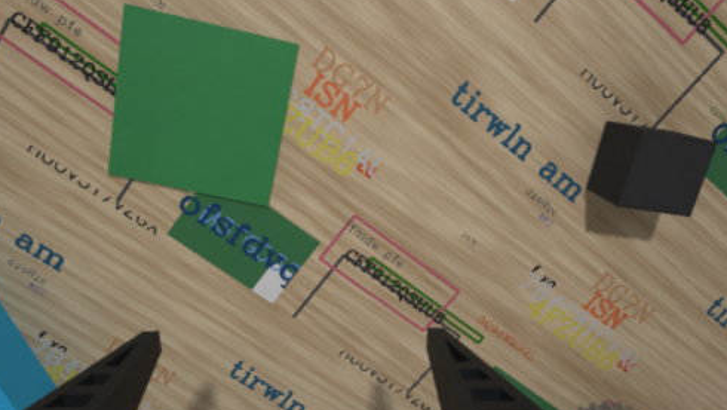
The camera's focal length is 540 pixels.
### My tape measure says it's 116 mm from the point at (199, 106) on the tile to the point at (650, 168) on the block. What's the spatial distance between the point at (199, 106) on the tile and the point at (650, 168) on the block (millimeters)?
116 mm

